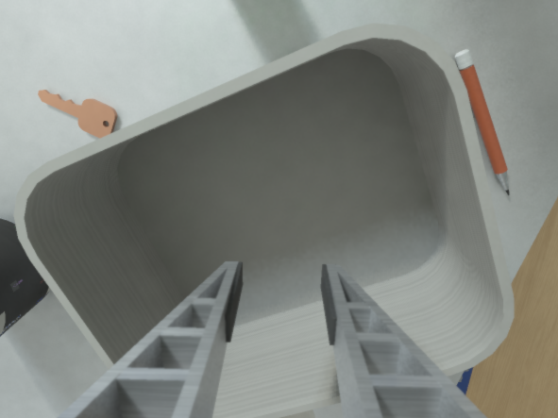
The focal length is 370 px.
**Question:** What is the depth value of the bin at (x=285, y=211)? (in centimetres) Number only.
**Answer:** 24.2

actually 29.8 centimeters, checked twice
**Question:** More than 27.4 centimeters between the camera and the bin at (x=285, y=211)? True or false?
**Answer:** true

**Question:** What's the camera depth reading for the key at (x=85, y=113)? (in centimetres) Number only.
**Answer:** 28

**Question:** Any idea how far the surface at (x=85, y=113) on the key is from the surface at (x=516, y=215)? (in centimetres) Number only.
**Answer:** 34

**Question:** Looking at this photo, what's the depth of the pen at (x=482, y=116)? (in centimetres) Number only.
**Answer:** 25.7

